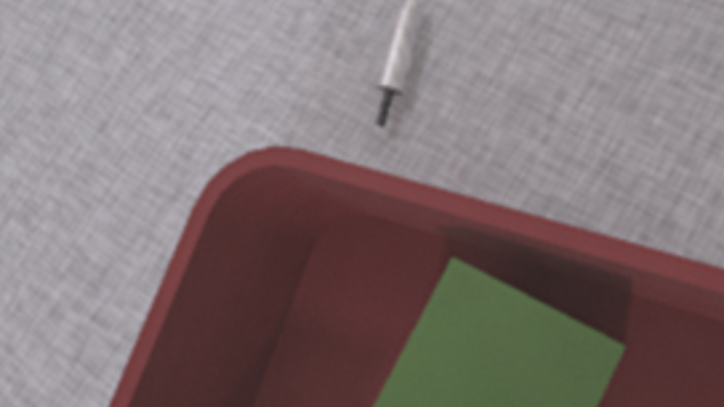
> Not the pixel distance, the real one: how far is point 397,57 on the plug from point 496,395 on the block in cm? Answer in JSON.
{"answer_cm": 13.1}
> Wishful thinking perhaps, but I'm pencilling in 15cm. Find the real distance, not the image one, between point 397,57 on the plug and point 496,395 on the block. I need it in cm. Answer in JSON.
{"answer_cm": 13.1}
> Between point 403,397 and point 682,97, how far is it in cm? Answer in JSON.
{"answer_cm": 13.5}
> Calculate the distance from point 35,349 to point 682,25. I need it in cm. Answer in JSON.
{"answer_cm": 27}
